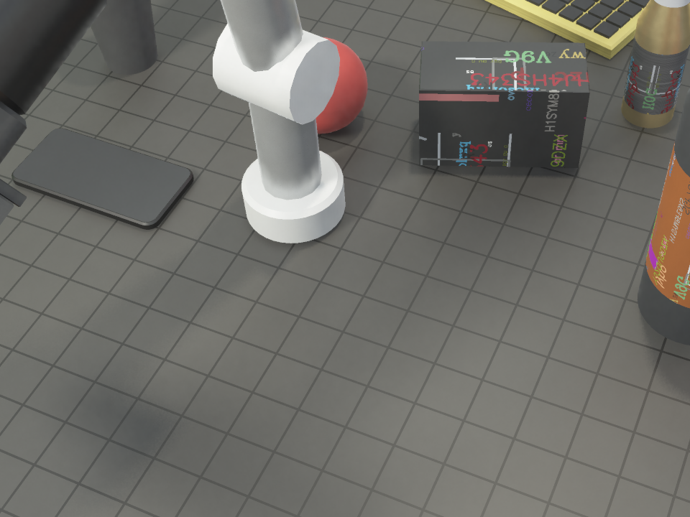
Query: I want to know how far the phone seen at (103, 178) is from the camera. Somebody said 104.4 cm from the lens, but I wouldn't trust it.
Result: 86.5 cm
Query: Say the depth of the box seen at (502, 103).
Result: 80.8 cm
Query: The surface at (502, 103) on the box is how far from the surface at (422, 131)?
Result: 6.8 cm
